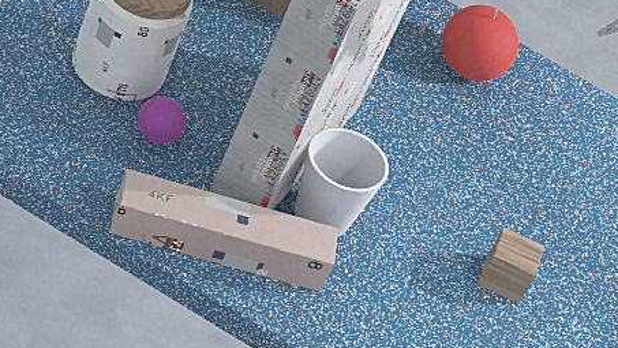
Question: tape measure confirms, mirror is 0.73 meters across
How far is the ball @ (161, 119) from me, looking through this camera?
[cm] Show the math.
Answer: True size ≈ 4.1 cm
Opposite edges: (138, 119), (184, 119)
Size in the image = 184 - 138 = 46 px
Focal length ≈ 2410 px
Distance from the camera = focal length × true size / size in the image = 2410 × 4.1 / 46 = 214.8 cm
